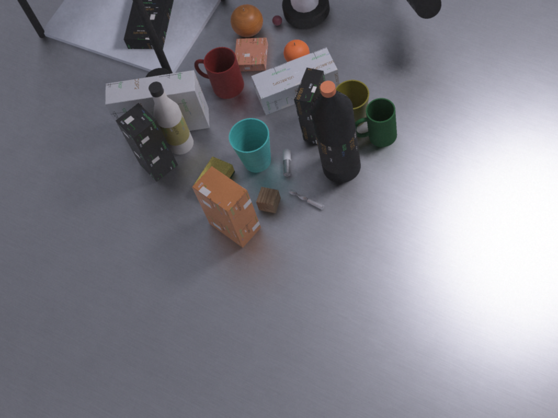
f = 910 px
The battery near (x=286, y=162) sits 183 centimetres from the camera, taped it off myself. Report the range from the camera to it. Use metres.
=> Depth: 1.83 m.
